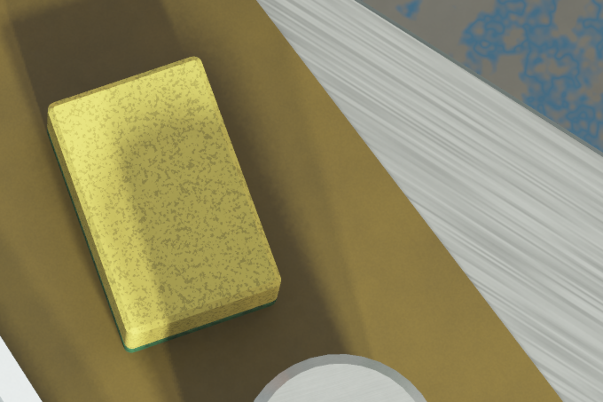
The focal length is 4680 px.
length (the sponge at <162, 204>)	0.09 m
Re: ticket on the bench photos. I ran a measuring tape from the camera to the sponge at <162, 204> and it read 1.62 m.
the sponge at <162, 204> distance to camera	1.62 m
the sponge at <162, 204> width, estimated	0.06 m
